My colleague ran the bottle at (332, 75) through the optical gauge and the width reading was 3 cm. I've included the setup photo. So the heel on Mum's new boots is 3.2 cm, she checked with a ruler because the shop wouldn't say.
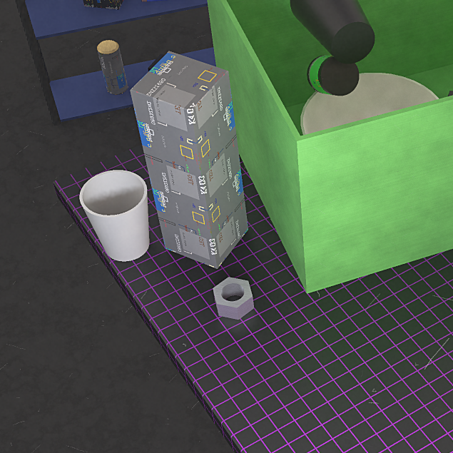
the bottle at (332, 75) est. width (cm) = 3
